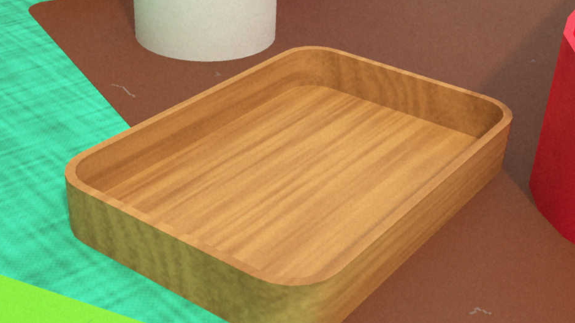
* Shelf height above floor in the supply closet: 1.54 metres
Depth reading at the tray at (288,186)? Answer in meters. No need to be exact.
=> 0.25 metres
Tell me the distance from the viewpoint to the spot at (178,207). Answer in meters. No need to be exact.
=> 0.24 metres
